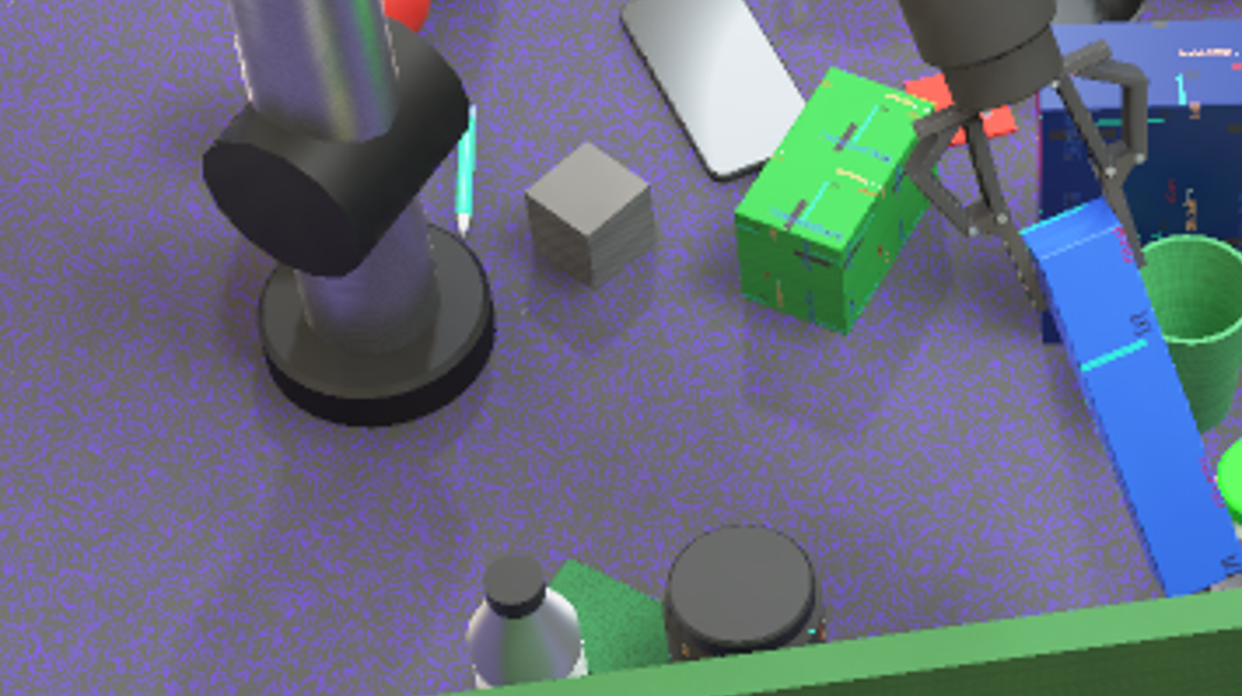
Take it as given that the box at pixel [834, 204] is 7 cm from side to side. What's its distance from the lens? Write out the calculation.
Actual span: about 7.0 cm (from the question)
Edge pixels: (772, 158), (903, 240)
Apparent span = sqrt((903 - 772)^2 + (240 - 158)^2) = 155 px
Focal length: about 4050 px
Depth = focal length * actual span / apparent span = 4050 * 7.0 / 155 = 182.9 cm
